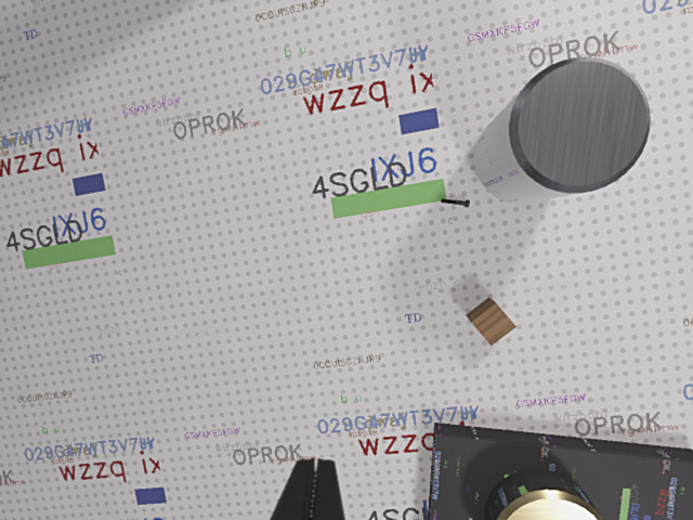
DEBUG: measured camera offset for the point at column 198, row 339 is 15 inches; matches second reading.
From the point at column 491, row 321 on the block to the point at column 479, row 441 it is 4.1 inches.
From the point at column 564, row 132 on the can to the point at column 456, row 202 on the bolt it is 4.7 inches.
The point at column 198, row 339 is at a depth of 15 inches.
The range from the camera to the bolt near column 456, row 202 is 13.3 inches.
